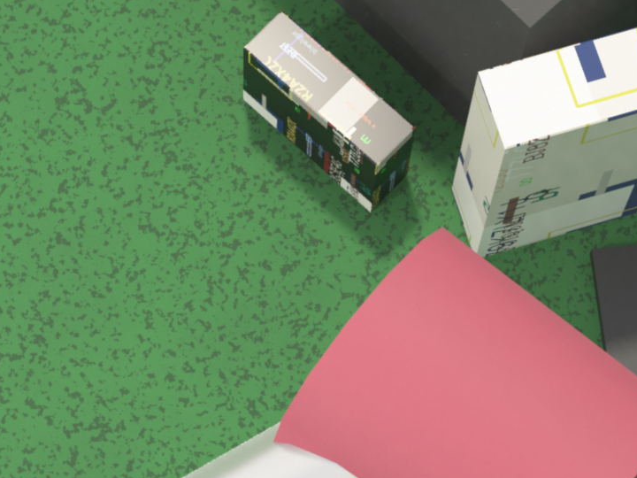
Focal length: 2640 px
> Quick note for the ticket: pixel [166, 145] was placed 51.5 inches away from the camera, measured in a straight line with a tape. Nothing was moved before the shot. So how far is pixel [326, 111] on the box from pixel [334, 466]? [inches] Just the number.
21.4
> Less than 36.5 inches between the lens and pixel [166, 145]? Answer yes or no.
no
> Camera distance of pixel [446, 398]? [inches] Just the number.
27.3
